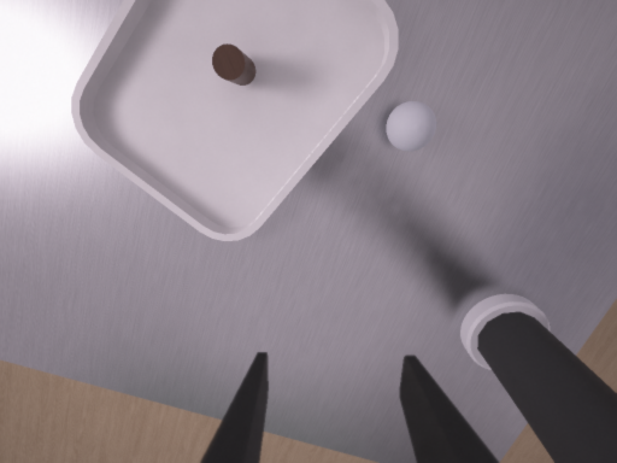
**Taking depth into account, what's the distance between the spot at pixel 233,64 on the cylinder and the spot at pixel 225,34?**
~6.2 centimeters

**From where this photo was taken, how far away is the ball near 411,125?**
~28.7 centimeters

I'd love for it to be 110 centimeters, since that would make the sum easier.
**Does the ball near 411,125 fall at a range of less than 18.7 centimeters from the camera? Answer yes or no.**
no

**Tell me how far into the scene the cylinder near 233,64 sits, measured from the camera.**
~26.3 centimeters

